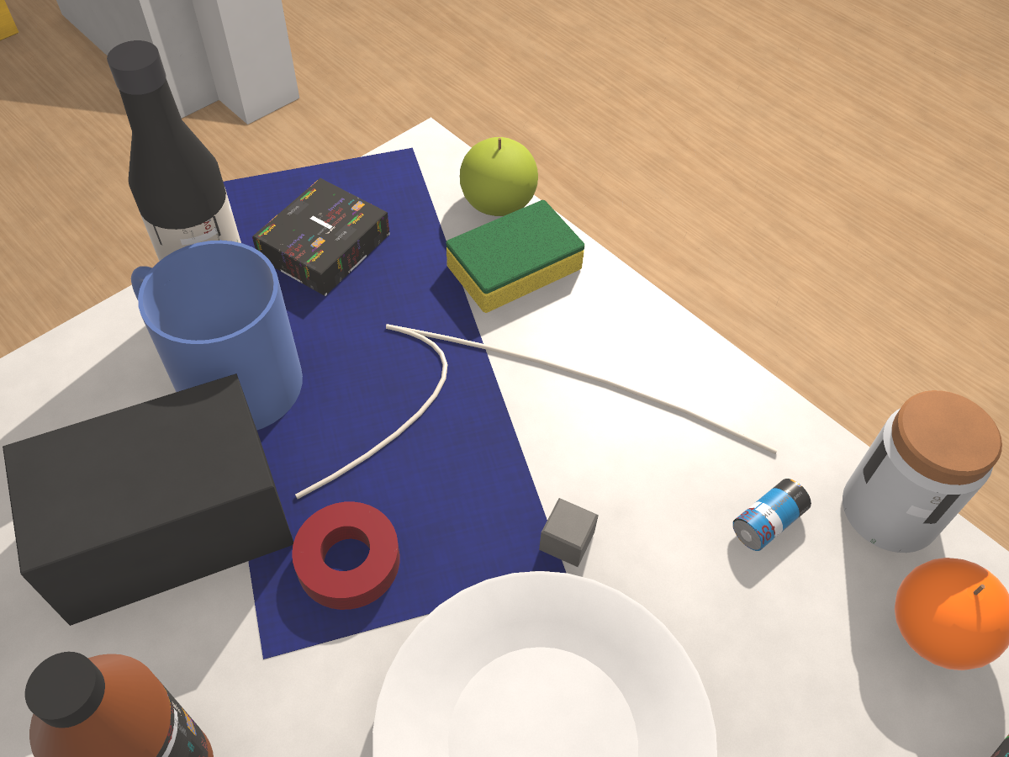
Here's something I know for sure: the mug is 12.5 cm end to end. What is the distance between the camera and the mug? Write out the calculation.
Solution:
True size = 12.5 cm (your figure)
Opposite edges: (187, 245), (267, 425)
Size in the image = √((267 - 187)² + (425 - 245)²) = 197 px
Focal length ≈ 930 px
Depth = focal length × true size / size in the image = 930 × 12.5 / 197 = 59.0 cm
